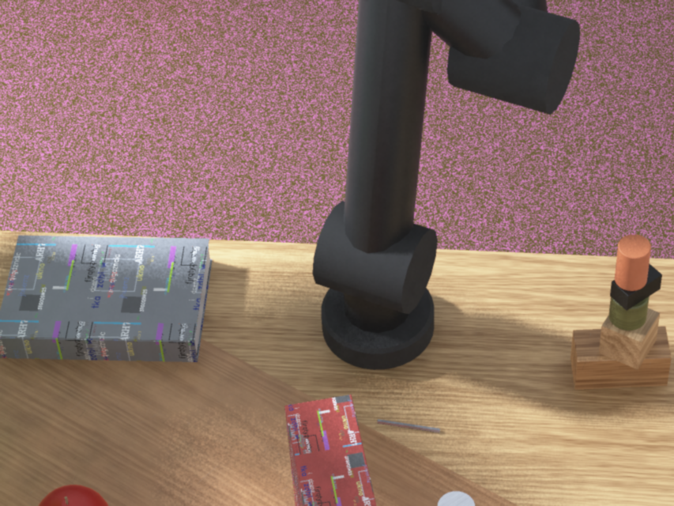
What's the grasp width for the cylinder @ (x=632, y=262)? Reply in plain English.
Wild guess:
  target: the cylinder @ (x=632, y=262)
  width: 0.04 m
About 0.03 m.

